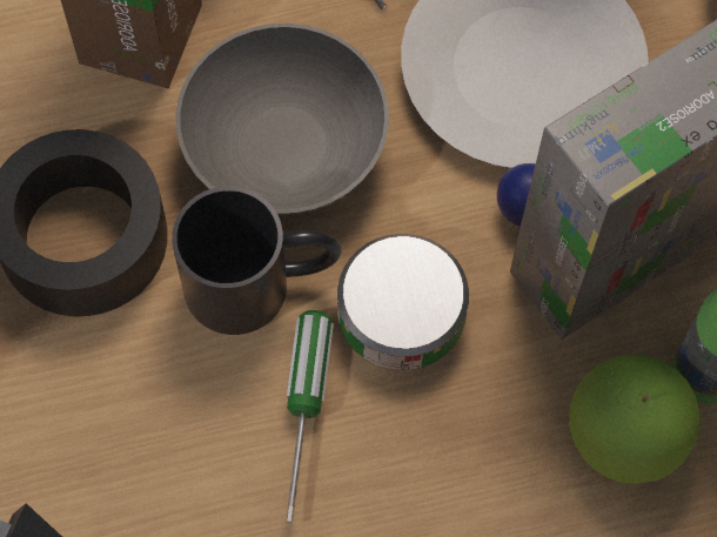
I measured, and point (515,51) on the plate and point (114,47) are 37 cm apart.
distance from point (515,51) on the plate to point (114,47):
37 cm
